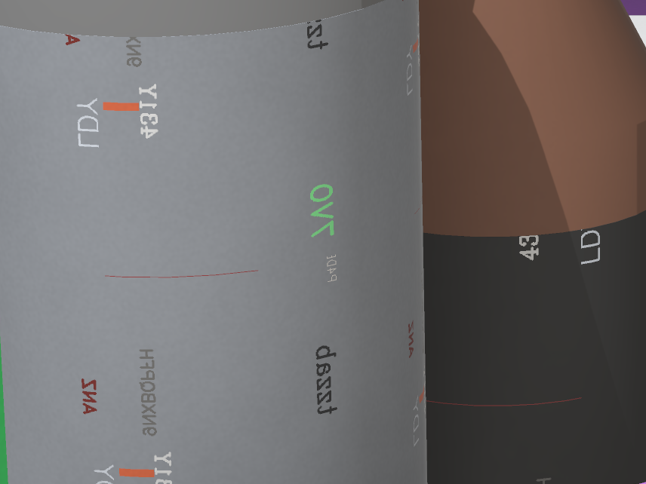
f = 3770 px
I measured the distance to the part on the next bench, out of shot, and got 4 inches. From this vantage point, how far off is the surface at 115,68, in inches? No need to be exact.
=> 22 inches
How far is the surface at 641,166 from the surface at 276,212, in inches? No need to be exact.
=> 4 inches
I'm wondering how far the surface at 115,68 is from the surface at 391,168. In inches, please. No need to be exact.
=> 2 inches
